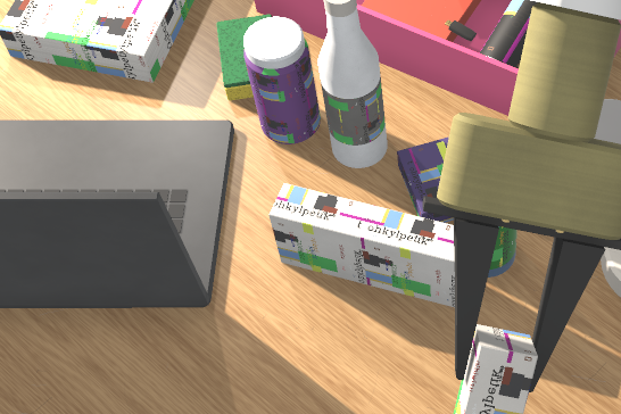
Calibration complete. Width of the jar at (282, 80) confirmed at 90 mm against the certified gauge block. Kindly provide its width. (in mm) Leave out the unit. 90
